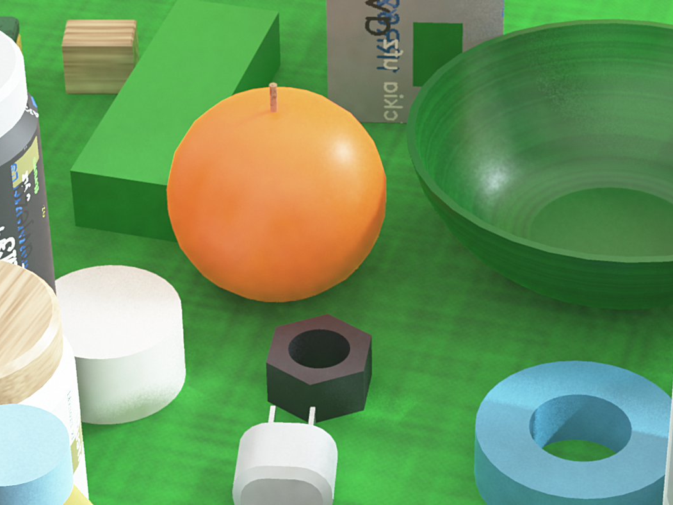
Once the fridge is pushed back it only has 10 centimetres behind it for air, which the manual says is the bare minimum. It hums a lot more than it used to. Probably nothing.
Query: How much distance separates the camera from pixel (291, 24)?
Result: about 100.8 centimetres
